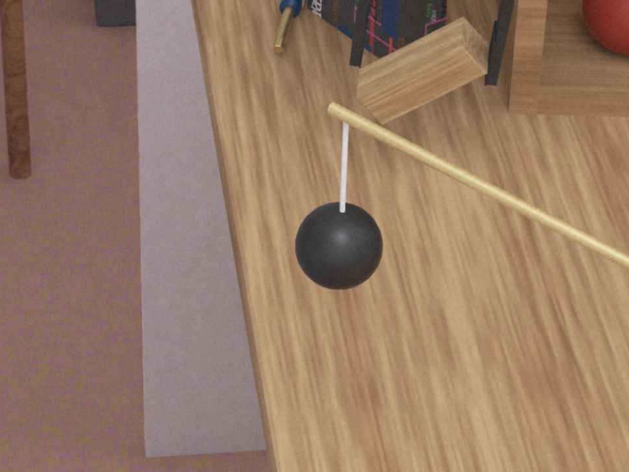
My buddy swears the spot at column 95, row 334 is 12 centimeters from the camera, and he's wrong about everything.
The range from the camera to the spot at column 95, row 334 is 262 centimeters.
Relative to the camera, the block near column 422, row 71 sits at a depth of 128 centimeters.
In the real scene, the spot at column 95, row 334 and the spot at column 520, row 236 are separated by 137 centimeters, point to point.
